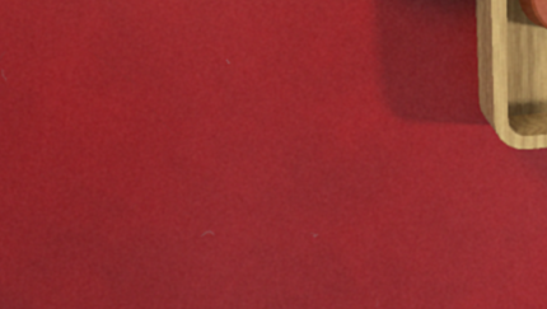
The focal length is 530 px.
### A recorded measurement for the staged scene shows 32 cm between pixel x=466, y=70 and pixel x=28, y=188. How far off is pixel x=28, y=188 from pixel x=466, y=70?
Straight line: 32 cm.

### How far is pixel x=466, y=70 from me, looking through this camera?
Depth: 32.9 cm.

